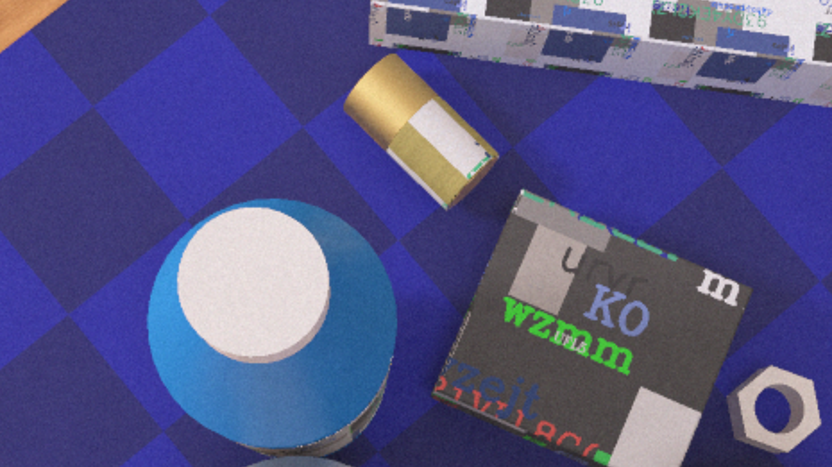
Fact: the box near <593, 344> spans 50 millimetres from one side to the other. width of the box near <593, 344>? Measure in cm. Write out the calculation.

True size = 5.0 cm, as given
Answer: 5.0 cm
